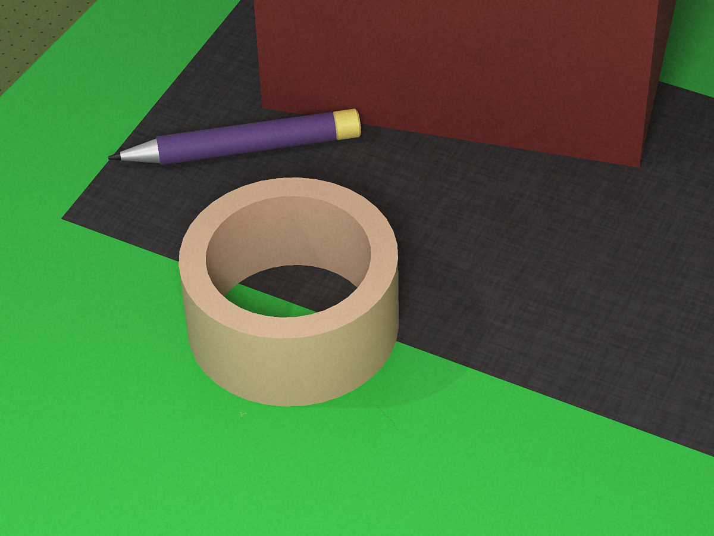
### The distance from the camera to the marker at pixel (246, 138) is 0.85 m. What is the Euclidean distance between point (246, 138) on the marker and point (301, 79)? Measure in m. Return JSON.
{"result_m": 0.04}

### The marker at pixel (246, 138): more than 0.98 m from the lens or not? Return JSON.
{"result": false}

